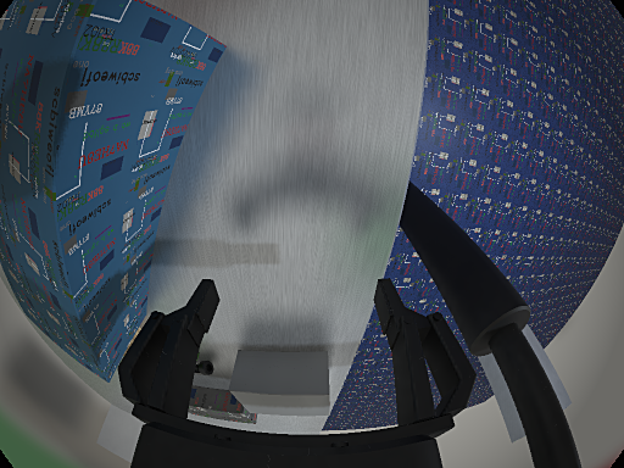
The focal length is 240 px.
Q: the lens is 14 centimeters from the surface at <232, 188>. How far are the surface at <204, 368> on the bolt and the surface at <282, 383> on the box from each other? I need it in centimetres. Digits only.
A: 11.2
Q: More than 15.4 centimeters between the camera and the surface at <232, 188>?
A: No.
